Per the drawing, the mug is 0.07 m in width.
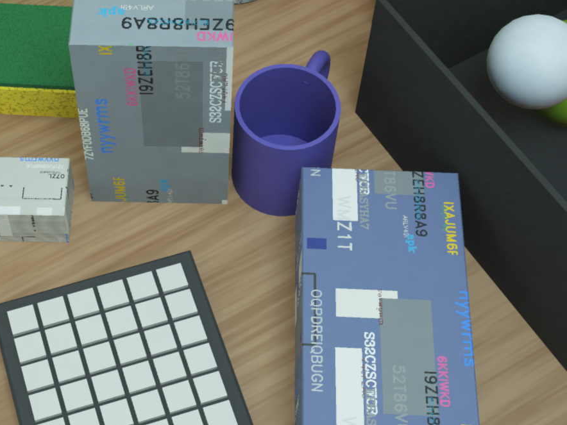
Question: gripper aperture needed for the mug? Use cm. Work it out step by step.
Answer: Real size = 7.0 cm, as given
No estimate is needed, so the answer is 7.0 cm.
